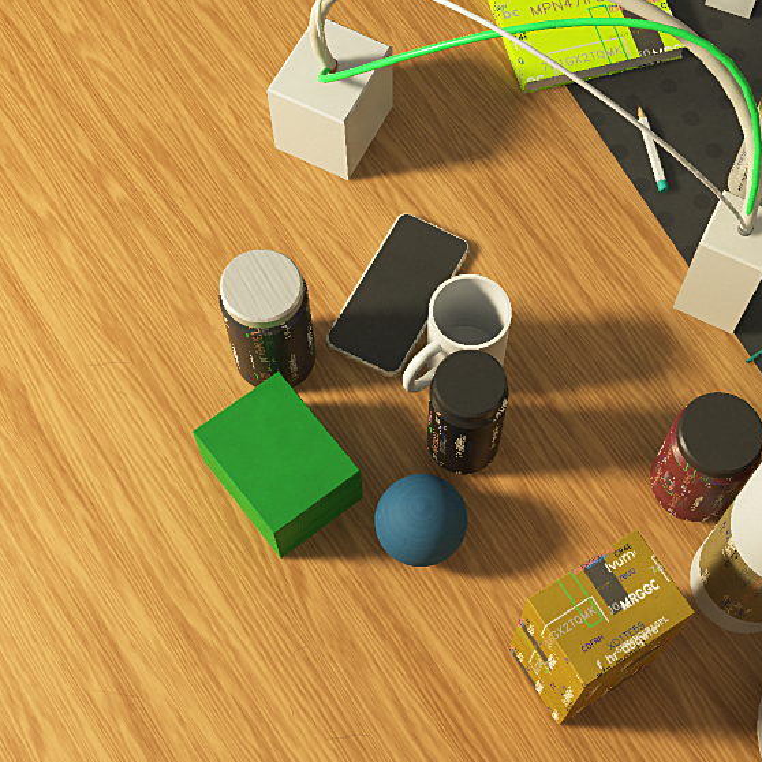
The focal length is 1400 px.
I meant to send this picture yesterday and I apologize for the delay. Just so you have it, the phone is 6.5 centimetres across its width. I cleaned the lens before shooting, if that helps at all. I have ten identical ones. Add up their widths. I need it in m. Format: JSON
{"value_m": 0.65}
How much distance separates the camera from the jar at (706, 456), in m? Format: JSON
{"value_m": 1.061}
